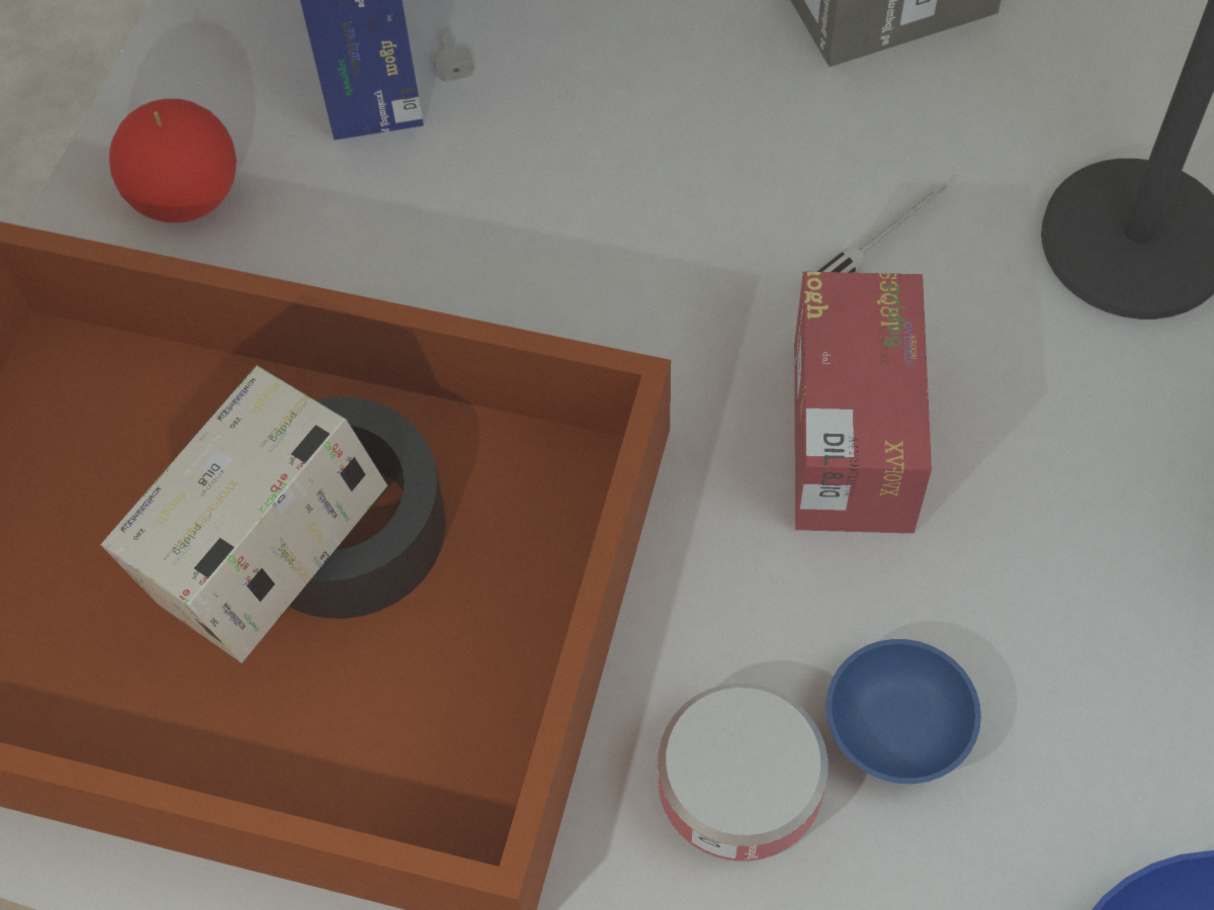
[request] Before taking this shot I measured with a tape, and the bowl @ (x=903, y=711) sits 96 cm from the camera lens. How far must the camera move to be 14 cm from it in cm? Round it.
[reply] That comes to 82 cm.
